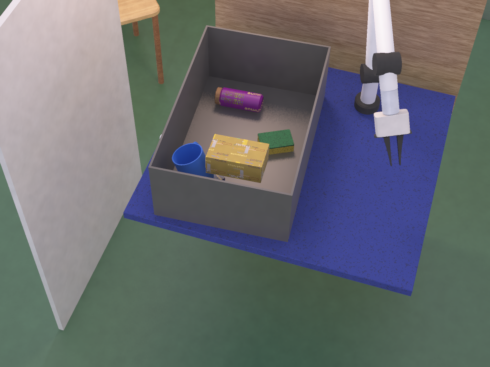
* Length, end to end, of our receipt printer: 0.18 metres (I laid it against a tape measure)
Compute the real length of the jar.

about 0.15 metres

